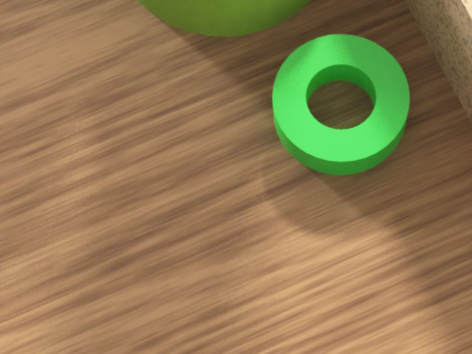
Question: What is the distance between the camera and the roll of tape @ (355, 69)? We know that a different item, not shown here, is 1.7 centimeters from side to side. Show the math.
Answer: Physical size ~ 6.1 cm
Endpoints: (273, 104), (408, 104)
Apparent size = 408 - 273 = 135 px
Focal length ~ 1250 px
Distance = focal length * physical size / apparent size = 1250 * 6.1 / 135 = 56.5 cm
